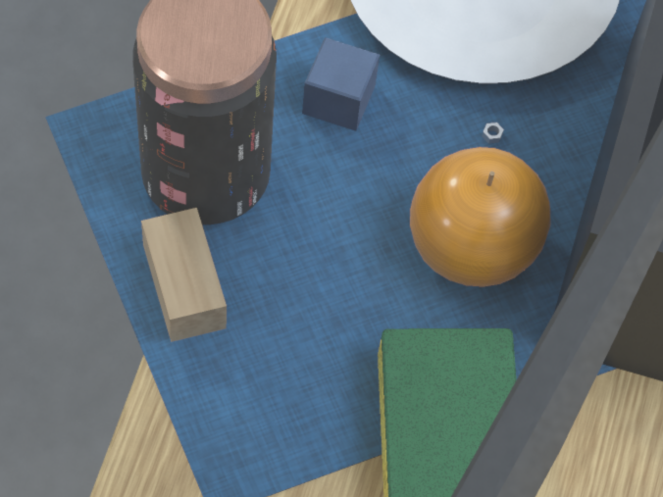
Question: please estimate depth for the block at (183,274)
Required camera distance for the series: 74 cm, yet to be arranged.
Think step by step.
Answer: Real size ≈ 6.4 cm
Opposite edges: (167, 215), (201, 334)
Size in pixels = √((201 - 167)² + (334 - 215)²) = 124 px
Focal length ≈ 1740 px
Distance from the camera = focal length × real size / size in pixels = 1740 × 6.4 / 124 = 89.8 cm
